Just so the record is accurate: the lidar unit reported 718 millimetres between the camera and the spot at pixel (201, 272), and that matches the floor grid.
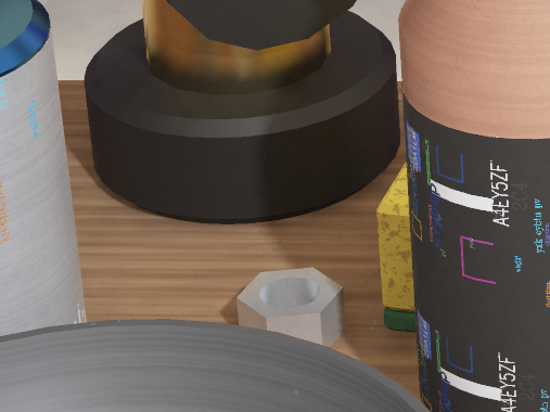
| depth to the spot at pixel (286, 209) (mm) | 734 |
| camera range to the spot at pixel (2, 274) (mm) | 637 |
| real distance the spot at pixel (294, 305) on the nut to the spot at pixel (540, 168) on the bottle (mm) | 122 |
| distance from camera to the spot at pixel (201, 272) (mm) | 718 |
